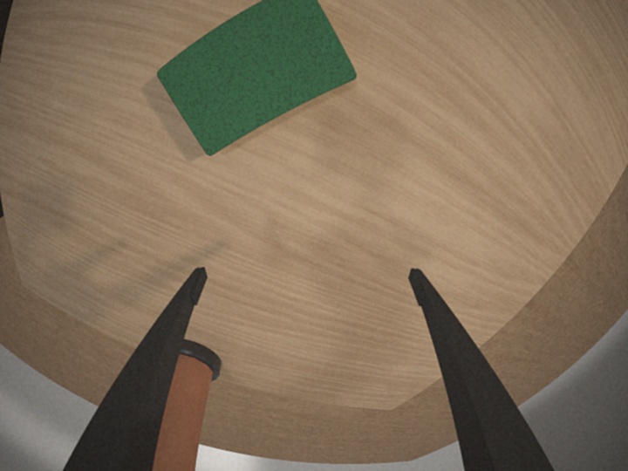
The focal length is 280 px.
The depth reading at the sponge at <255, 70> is 14.5 cm.
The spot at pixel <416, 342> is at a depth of 33.3 cm.
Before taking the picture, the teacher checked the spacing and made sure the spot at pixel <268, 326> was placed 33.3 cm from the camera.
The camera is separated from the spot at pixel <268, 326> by 33.3 cm.
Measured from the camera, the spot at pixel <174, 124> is 19.9 cm away.
